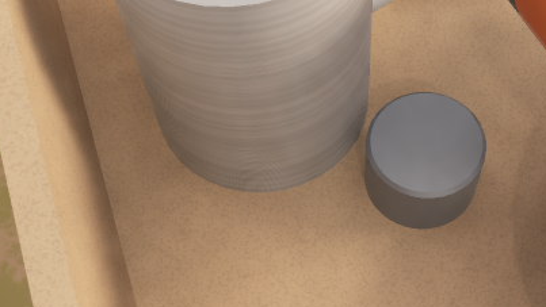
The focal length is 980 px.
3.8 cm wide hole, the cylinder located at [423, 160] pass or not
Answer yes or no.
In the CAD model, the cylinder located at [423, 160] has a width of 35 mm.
yes
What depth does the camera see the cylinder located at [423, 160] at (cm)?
The camera is 29.3 cm from the cylinder located at [423, 160].
